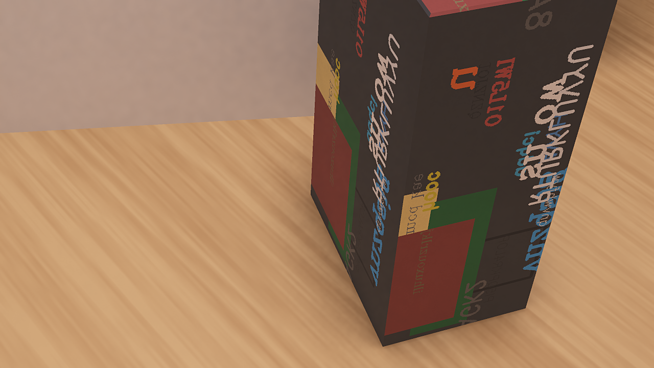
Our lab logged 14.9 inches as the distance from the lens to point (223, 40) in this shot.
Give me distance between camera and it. The depth is 14.9 inches.
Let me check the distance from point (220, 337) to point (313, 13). Straight line: 5 inches.
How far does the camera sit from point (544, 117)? Depth: 10.9 inches.
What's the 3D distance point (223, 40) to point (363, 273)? 4.3 inches
